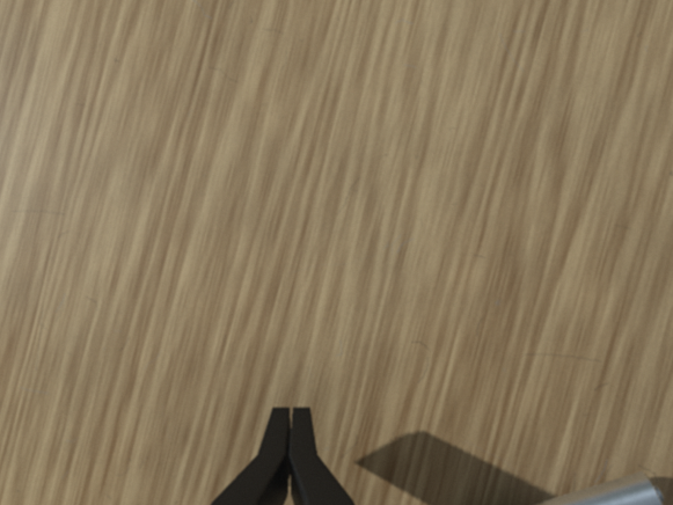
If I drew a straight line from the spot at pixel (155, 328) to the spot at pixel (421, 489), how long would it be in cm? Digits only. 8.3
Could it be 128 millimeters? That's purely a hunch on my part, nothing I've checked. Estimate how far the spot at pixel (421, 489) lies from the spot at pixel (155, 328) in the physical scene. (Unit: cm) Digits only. 8.3
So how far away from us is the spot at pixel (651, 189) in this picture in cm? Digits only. 14.1
